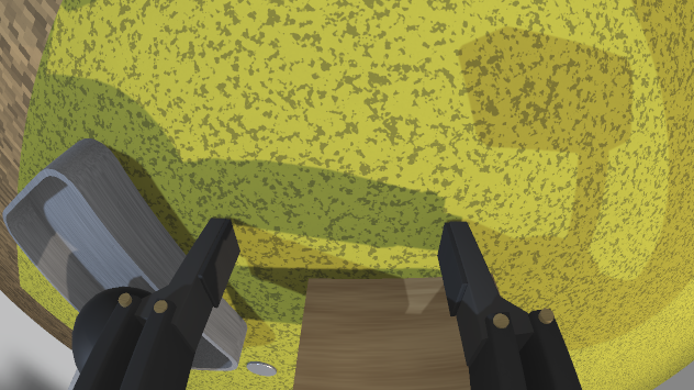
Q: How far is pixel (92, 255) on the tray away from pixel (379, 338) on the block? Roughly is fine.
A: 0.16 m.
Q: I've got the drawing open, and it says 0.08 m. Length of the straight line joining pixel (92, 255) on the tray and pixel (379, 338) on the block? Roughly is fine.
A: 0.08 m.
